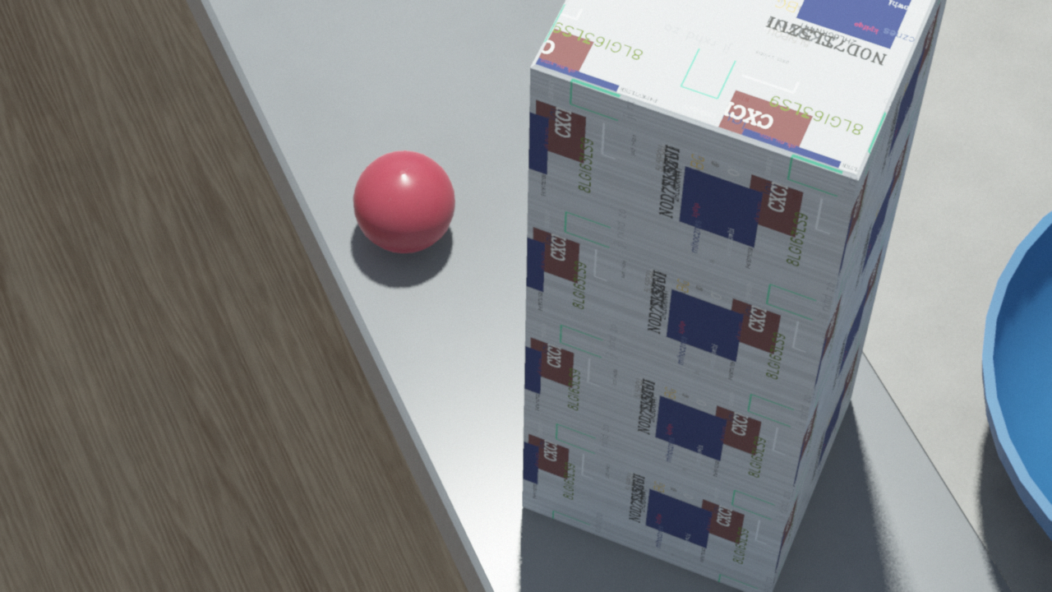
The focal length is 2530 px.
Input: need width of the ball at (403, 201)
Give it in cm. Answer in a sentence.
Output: I'd put it at 3 centimeters.
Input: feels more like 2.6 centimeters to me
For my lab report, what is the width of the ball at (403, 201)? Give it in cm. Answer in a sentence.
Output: I'd say 3 centimeters.
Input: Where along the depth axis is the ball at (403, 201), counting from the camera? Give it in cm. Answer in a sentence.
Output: It's about 75.2 centimeters away.
